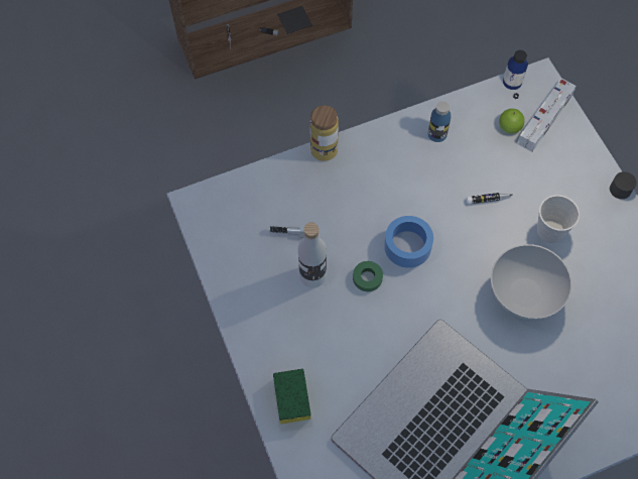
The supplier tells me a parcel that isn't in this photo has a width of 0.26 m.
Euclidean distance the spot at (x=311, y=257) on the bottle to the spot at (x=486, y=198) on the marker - 0.5 m
